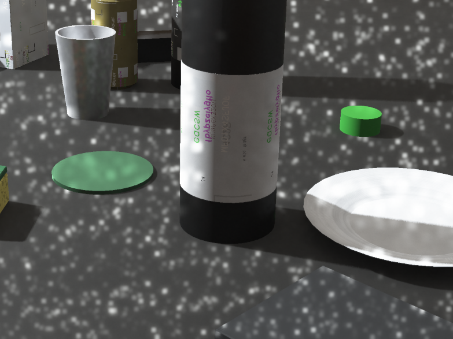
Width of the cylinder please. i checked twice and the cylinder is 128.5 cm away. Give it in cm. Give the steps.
Depth = 128.5 cm (your figure)
Edge pixels: (340, 119), (380, 122)
Size in the image = sqrt((380 - 340)^2 + (122 - 119)^2) = 40 px
Focal length: about 850 px
Actual size = depth * size in the image / focal length = 128.5 * 40 / 850 = 6.0 cm
